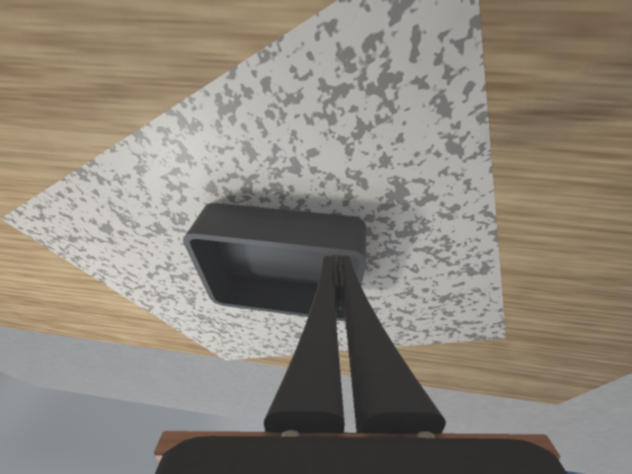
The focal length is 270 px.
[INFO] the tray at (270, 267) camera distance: 29.2 cm
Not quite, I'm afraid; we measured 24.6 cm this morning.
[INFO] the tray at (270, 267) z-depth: 24.6 cm
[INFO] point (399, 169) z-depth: 16.5 cm
